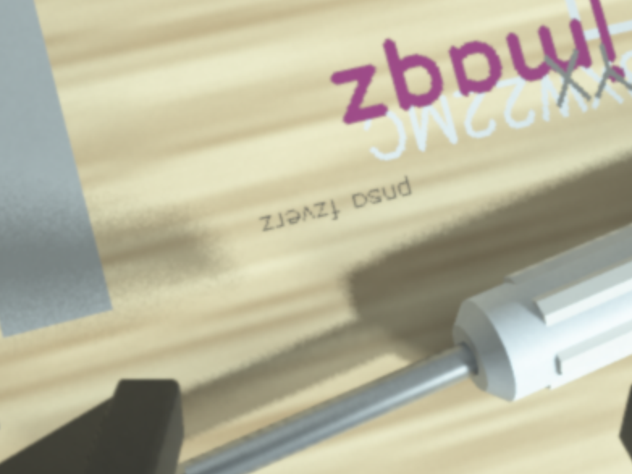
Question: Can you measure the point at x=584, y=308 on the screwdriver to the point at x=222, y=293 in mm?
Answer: 55 mm

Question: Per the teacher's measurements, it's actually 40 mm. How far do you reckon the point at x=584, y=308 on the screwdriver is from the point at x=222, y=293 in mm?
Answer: 40 mm

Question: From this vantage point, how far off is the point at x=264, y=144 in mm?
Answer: 91 mm

